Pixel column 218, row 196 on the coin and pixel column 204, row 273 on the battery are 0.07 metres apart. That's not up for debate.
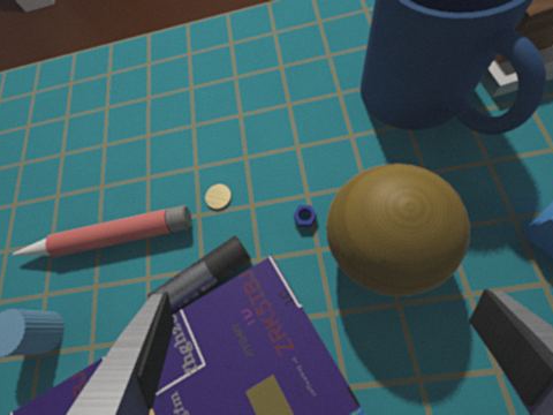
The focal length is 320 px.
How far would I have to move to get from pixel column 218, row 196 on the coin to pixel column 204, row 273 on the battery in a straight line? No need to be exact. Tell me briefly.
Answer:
0.07 metres, going by the figure you gave.
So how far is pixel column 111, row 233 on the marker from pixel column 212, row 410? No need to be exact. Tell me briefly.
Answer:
0.15 metres
